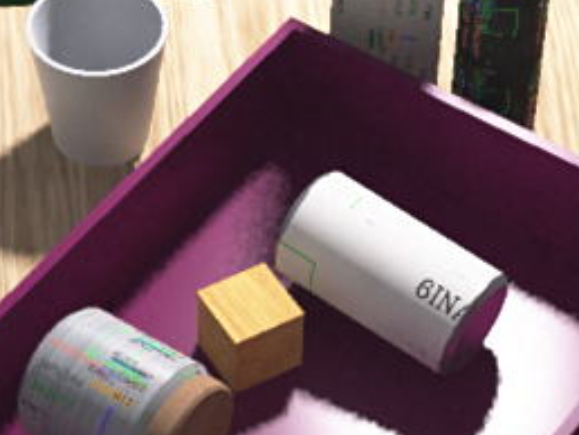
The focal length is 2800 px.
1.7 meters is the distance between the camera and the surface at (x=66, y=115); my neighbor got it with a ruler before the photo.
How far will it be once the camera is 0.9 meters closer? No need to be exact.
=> 0.8 meters
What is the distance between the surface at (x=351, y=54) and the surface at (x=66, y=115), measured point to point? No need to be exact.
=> 0.2 meters
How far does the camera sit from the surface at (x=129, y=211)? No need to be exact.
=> 1.6 meters
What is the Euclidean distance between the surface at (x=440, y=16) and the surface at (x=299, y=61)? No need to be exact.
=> 0.1 meters
